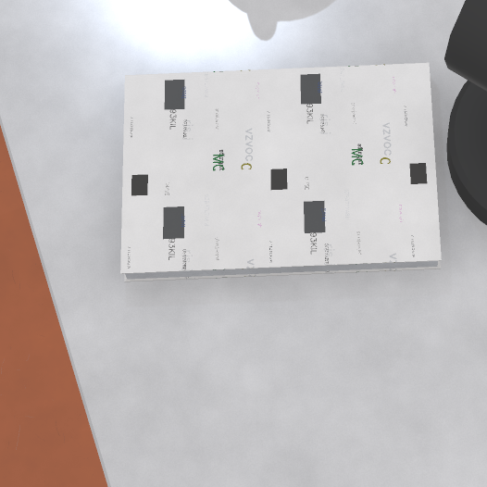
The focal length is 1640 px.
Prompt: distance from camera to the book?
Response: 1.11 m.

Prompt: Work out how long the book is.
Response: 0.211 m.

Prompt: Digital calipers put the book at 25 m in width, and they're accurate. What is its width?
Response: It looks closer to 0.146 m, so I'd double-check that 25 m.

